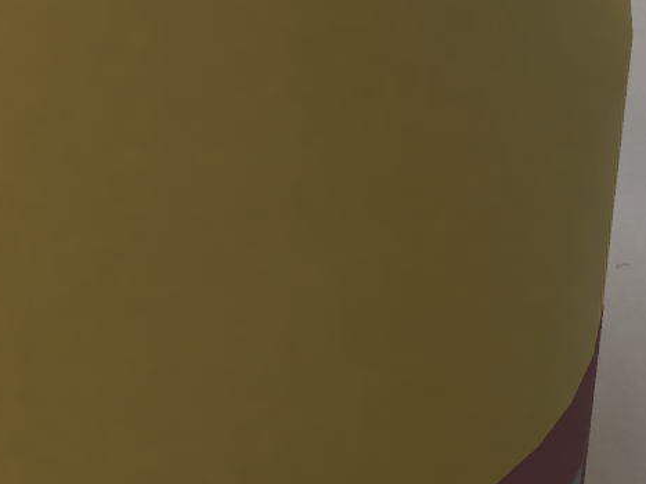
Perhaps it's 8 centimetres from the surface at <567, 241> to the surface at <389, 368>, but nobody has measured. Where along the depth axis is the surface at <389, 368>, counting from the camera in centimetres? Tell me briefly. Around 21.5 centimetres.
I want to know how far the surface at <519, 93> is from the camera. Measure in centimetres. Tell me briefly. Around 20.9 centimetres.
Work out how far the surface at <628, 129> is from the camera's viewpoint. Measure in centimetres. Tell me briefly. Maybe 49.3 centimetres.
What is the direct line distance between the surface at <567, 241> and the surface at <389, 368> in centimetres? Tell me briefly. Looks like 2.1 centimetres.
